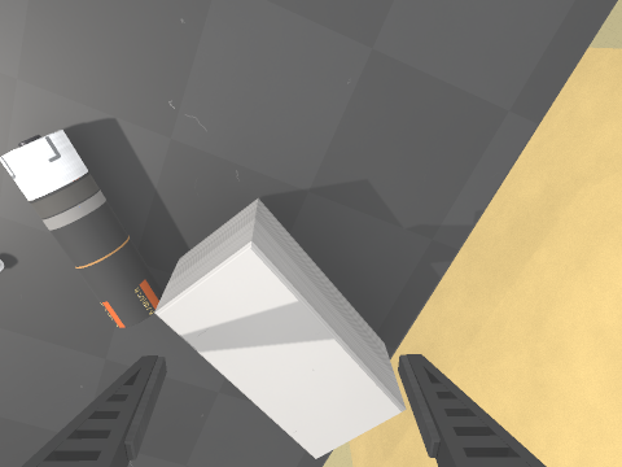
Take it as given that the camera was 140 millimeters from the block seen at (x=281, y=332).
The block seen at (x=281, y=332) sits 140 millimeters from the camera.
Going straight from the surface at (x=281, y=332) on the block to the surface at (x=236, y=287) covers 22 millimeters.
